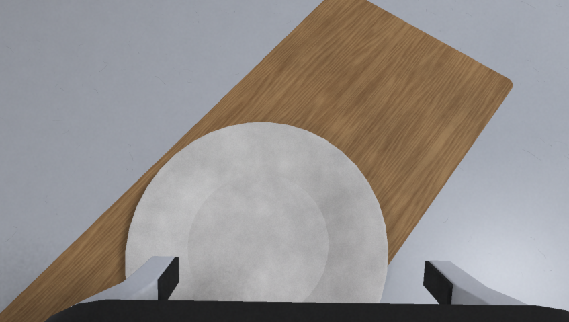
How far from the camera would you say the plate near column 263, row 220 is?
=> 0.308 metres
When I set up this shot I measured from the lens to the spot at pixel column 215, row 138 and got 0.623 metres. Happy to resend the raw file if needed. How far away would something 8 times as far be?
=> 4.984 metres
